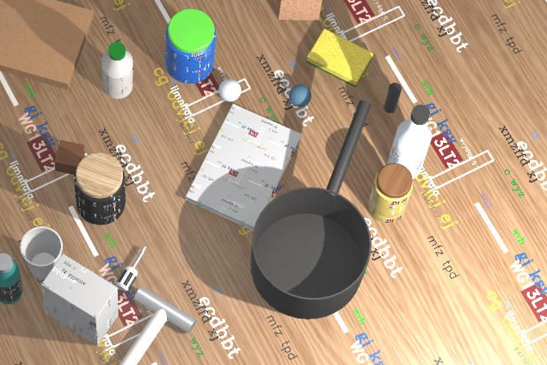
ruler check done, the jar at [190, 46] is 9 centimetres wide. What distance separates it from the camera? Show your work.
Actual size = 9.0 cm (given)
Edge pixels: (165, 46), (214, 46)
Size in pixels = 214 - 165 = 49 px
Focal length ≈ 2090 px
Distance = focal length * actual size / size in pixels = 2090 * 9.0 / 49 = 383.9 cm
